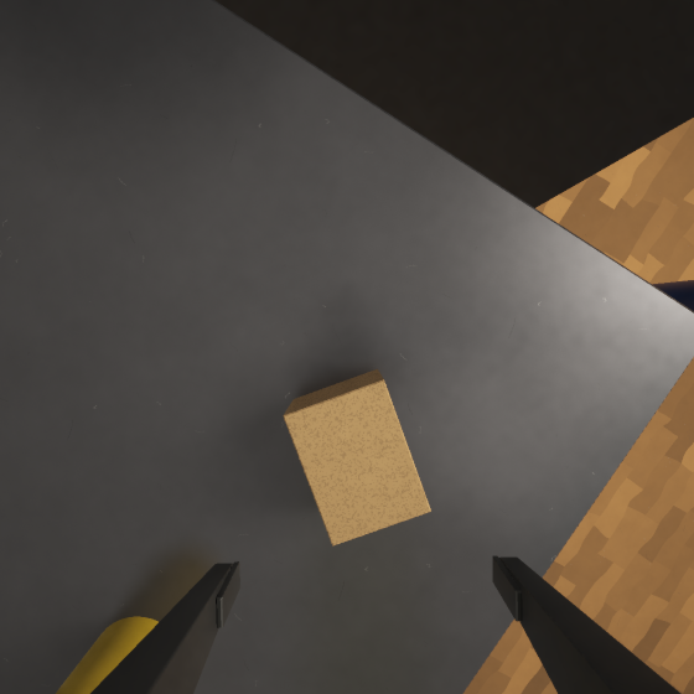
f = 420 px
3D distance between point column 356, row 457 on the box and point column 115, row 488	0.186 m
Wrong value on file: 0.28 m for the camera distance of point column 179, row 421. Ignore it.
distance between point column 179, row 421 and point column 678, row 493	1.538 m
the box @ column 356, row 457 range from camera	0.251 m
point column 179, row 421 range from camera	0.301 m
